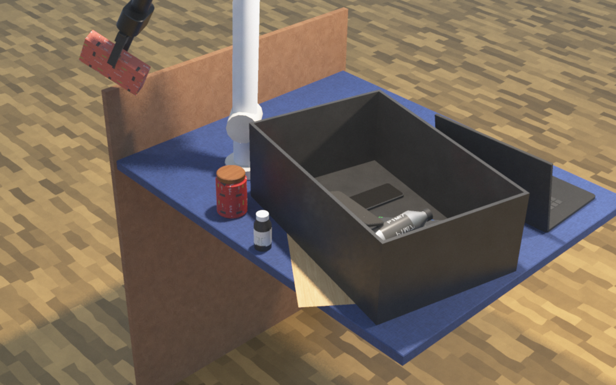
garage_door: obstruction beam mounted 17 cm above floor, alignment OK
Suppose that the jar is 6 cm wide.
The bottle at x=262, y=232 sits 172 cm from the camera.
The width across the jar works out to 6 cm.
